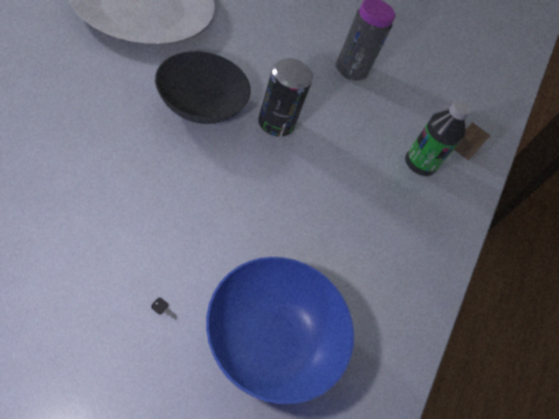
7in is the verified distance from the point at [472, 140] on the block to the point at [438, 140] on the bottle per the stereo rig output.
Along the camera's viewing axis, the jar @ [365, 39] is 46in out.
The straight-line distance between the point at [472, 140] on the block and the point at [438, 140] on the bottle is 7in.
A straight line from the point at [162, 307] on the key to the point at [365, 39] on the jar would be 30in long.
